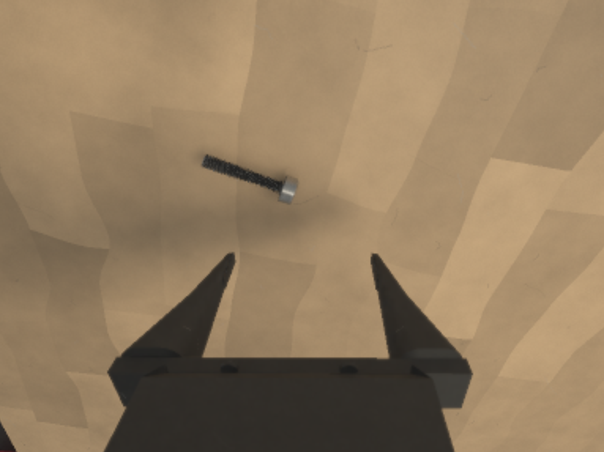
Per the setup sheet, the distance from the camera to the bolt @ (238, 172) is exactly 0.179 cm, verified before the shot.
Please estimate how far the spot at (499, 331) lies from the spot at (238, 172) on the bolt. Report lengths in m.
0.219 metres

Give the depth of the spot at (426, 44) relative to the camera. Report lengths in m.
0.148 metres

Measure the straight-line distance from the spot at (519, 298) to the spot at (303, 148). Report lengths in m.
0.181 metres

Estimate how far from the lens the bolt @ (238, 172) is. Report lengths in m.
I think there's been a mix-up: it looks like 0.179 metres, not 0.179 cm.

